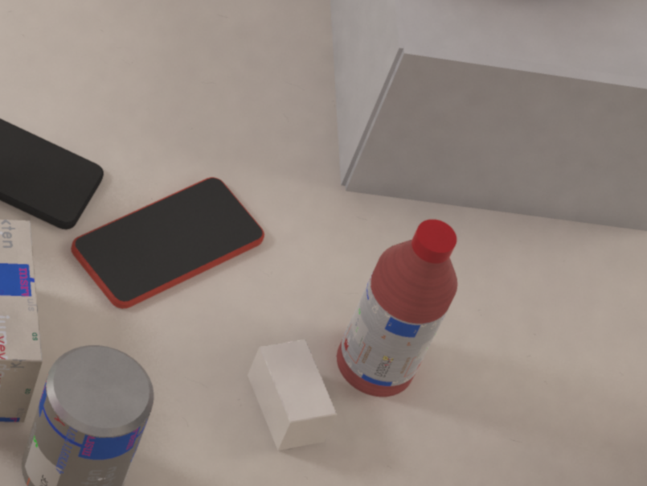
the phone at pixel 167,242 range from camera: 1.93 m.
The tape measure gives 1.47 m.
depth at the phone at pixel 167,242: 1.47 m.
